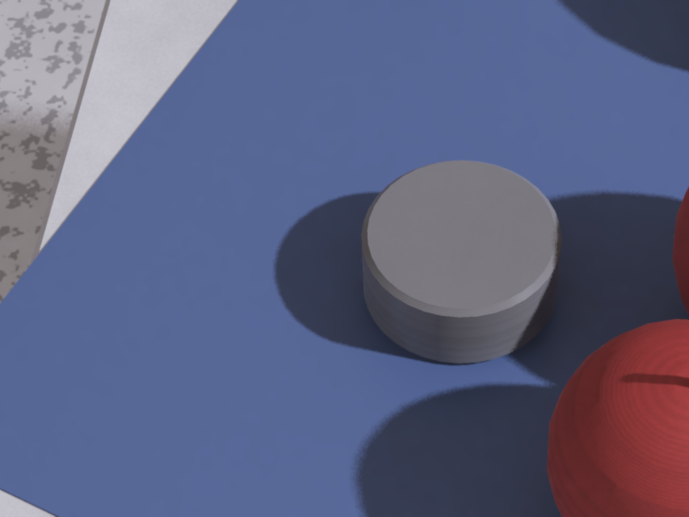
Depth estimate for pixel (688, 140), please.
About 63 centimetres

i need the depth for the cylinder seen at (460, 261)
About 58 centimetres

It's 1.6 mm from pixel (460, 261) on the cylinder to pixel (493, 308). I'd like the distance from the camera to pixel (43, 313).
About 60.1 centimetres

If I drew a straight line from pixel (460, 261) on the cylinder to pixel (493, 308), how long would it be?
About 1.6 centimetres, going by the photo. Is 1.6 mm a typo?

